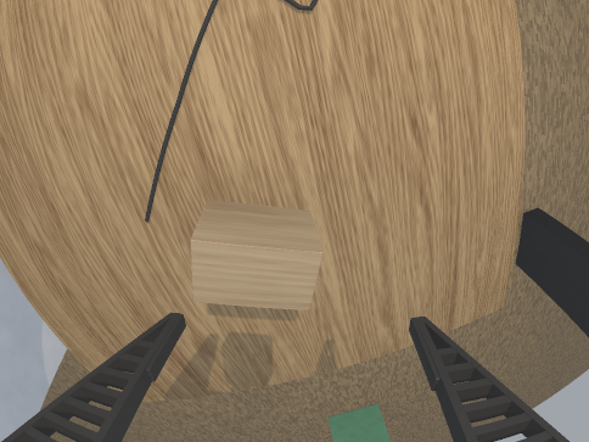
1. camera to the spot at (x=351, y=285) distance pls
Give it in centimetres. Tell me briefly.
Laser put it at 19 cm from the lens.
The stated value is 19 cm.
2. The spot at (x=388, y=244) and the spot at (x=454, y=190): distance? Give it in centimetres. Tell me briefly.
5 cm
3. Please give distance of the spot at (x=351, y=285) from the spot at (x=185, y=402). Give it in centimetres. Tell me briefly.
I get 142 cm.
